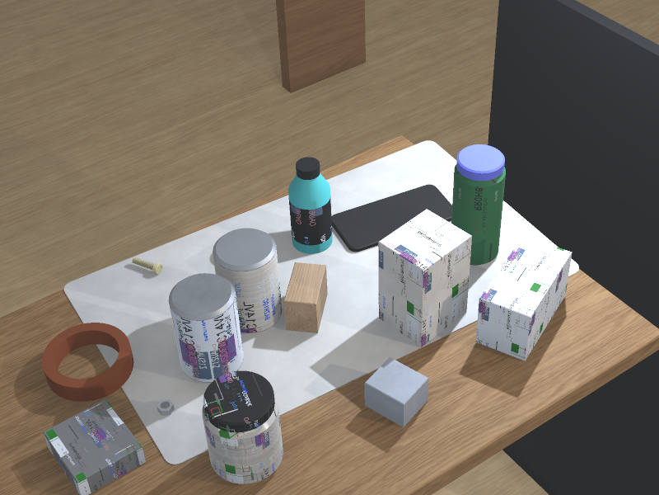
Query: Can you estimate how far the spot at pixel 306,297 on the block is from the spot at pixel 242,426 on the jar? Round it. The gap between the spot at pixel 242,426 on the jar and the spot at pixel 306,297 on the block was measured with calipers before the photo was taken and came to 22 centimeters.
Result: 22 centimeters.
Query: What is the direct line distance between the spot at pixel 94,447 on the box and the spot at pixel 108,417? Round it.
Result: 4 centimeters.
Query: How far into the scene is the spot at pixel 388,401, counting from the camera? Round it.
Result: 107 centimeters.
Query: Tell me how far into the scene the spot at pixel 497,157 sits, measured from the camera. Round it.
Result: 118 centimeters.
